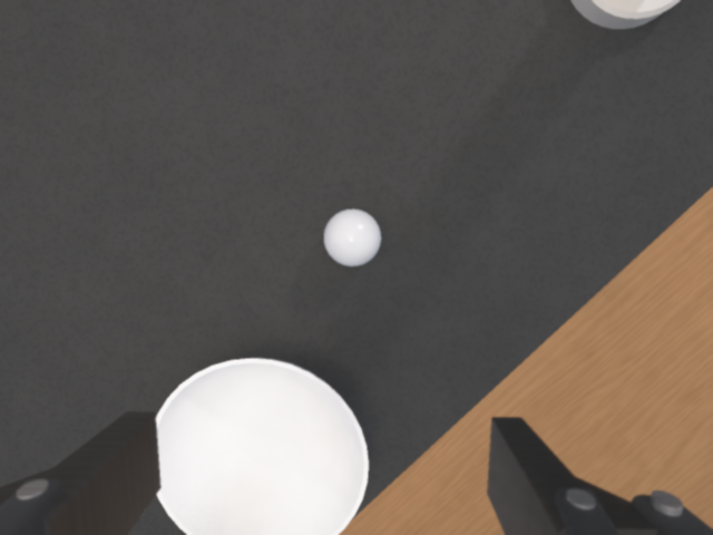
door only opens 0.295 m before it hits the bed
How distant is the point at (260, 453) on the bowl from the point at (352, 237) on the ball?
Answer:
0.21 m
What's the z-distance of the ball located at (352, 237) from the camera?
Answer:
0.289 m
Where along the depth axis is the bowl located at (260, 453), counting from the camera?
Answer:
0.358 m
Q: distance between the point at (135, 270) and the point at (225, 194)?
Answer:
0.1 m
